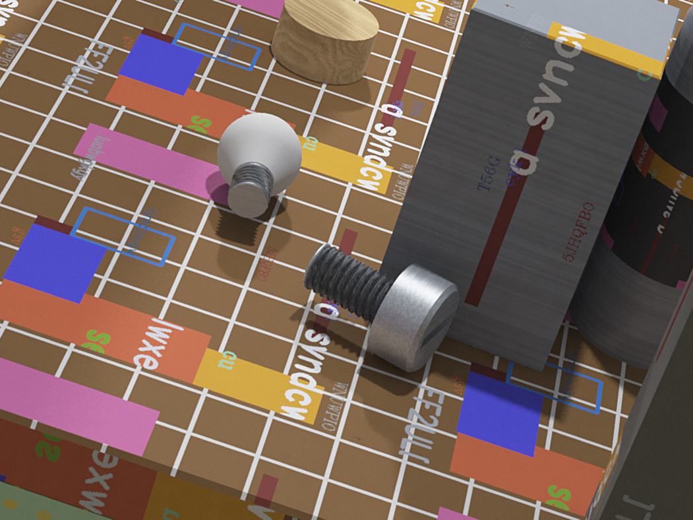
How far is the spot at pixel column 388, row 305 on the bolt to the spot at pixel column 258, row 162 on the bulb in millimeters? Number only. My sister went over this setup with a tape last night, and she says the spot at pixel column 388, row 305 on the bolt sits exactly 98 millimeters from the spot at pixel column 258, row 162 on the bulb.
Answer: 98
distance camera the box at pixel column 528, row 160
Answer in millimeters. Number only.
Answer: 877
